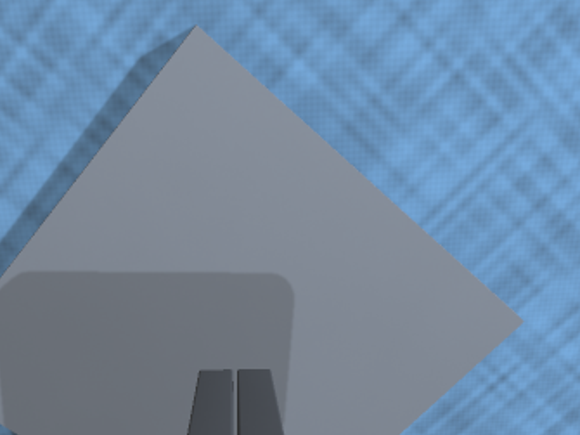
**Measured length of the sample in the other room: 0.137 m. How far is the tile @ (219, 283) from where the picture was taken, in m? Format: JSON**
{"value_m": 0.156}

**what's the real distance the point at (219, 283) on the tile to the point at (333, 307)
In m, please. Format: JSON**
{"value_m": 0.029}

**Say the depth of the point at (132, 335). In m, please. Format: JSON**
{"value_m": 0.157}

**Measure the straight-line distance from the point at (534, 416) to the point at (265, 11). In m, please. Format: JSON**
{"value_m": 0.131}

